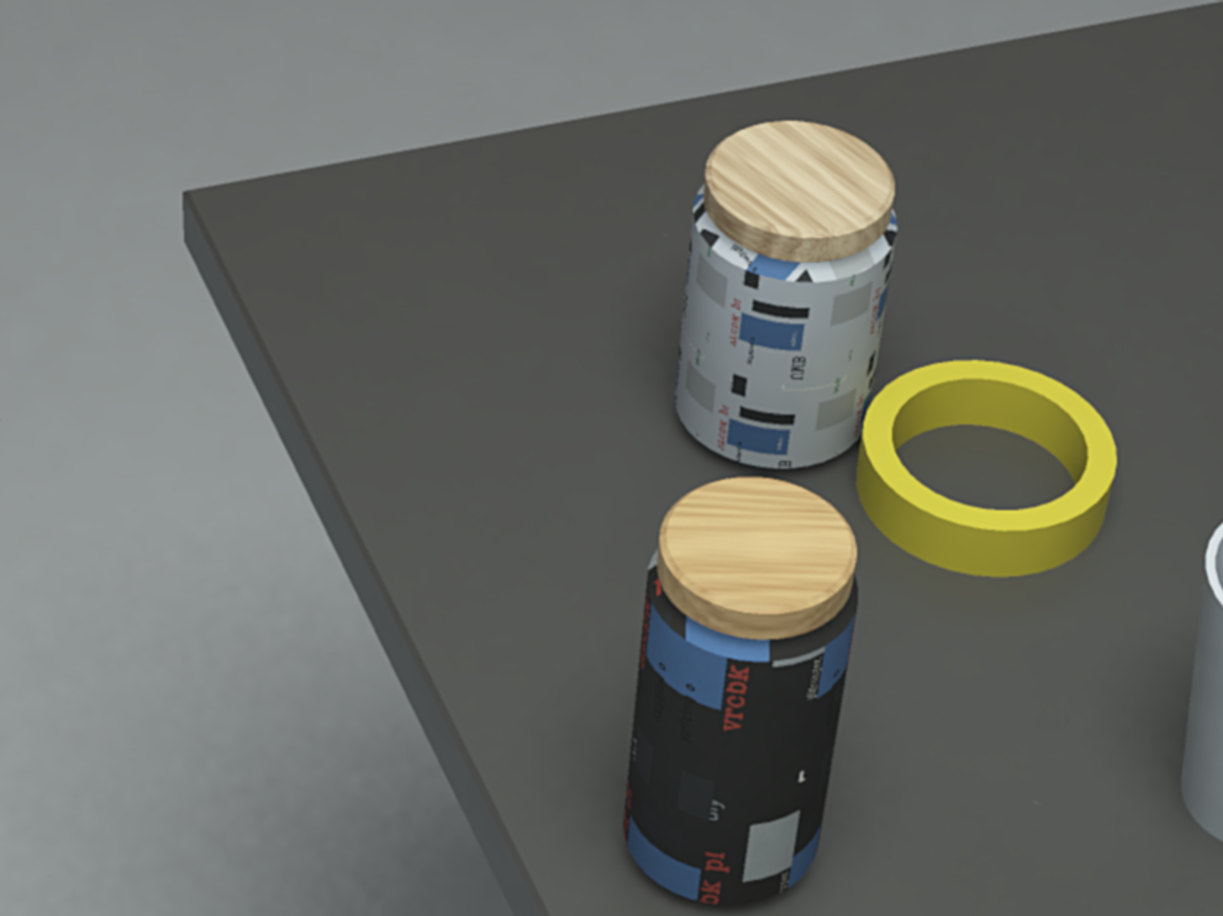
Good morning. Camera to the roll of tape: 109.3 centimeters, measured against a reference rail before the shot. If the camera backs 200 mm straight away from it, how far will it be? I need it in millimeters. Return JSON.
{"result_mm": 1293}
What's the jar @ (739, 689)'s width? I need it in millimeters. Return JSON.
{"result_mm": 61}
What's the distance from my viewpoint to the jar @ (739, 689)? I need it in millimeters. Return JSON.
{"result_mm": 916}
